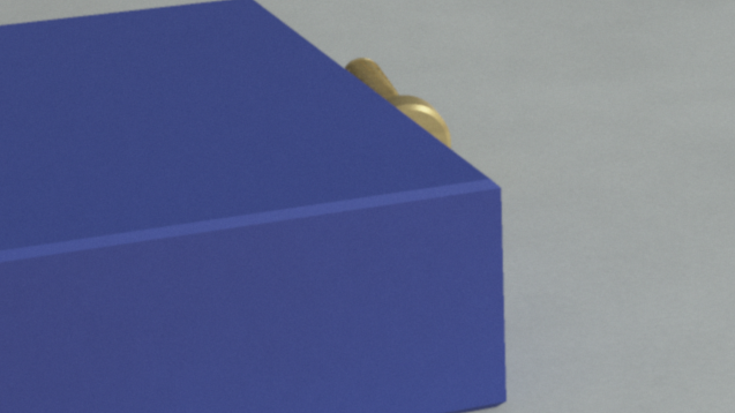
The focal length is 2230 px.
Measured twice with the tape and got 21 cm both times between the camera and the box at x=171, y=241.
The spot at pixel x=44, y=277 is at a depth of 21 cm.
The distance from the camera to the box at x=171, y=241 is 21 cm.
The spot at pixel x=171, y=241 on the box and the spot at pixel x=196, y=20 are 8 cm apart.
